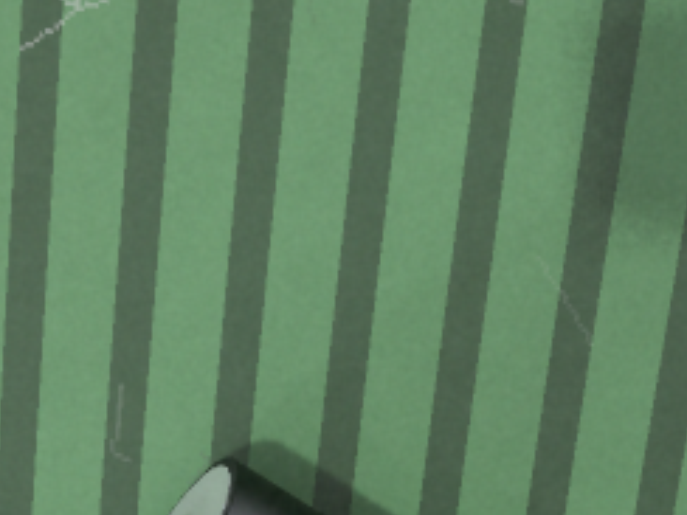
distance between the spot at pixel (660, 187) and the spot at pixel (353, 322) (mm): 46
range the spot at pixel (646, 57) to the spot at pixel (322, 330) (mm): 57
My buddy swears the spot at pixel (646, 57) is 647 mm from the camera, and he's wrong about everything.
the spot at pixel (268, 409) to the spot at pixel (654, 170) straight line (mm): 63
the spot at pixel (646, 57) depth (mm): 177
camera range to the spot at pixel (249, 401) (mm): 179
